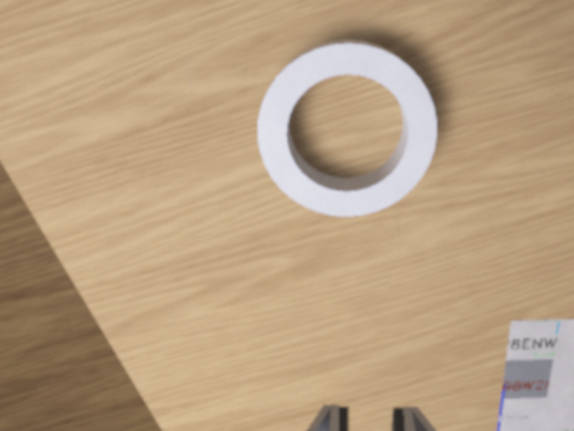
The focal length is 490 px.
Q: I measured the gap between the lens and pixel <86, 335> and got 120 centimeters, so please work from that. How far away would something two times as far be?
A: 240 centimeters
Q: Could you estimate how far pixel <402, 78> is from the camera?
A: 23.1 centimeters
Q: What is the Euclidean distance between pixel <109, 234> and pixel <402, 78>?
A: 19.3 centimeters
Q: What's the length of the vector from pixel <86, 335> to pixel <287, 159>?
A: 108.6 centimeters
